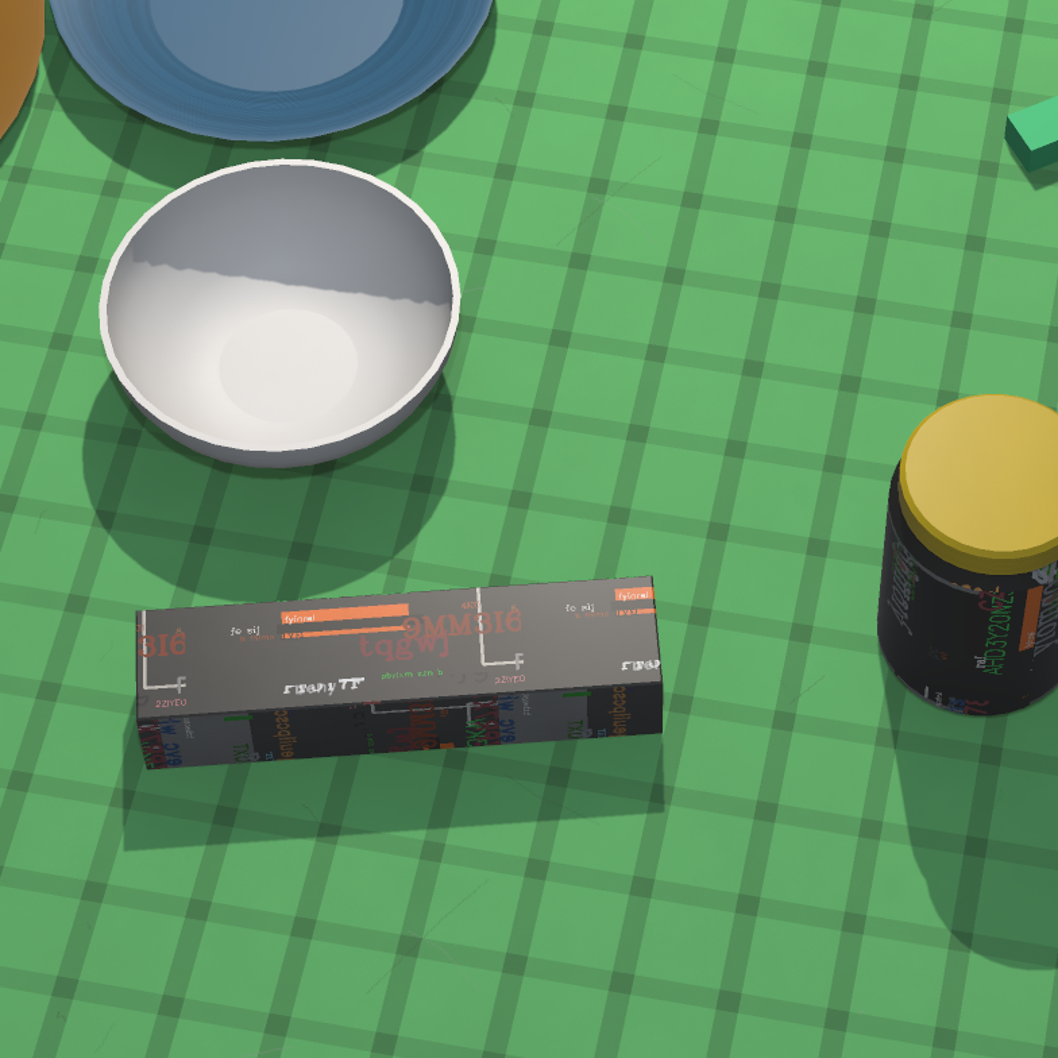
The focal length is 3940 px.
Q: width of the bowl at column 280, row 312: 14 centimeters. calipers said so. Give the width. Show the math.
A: Real span = 14.0 cm (your figure)
No estimate is needed, so the answer is 14.0 cm.
